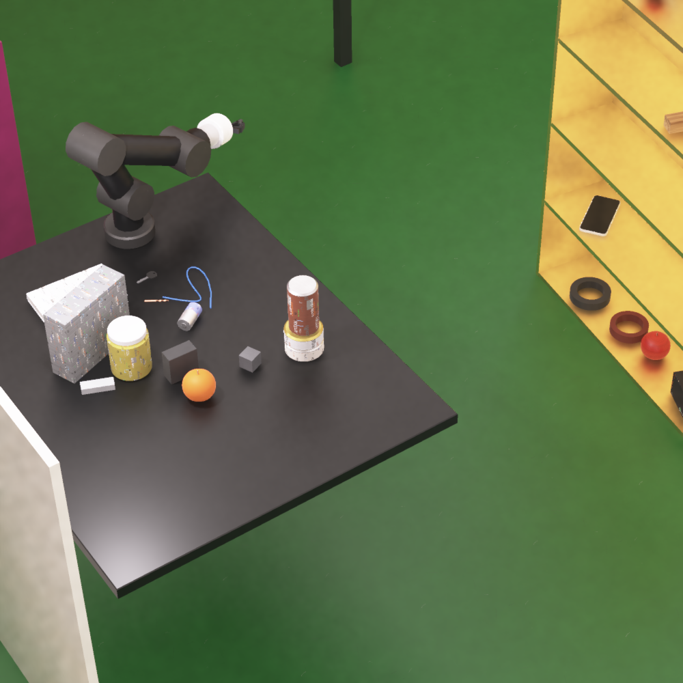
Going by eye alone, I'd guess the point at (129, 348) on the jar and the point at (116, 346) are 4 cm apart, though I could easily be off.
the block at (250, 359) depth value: 381 cm
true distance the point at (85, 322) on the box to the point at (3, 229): 114 cm
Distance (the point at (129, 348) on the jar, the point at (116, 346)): 3 cm
